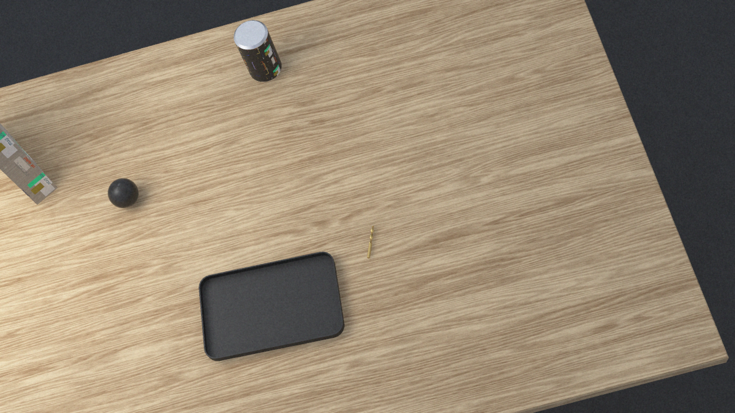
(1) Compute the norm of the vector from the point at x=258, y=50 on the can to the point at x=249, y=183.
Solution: 25 cm
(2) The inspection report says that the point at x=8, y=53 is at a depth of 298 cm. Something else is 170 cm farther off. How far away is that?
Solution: 468 cm
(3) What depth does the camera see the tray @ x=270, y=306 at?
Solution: 179 cm
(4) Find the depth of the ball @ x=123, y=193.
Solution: 188 cm
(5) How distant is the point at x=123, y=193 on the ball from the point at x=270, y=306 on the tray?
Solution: 36 cm
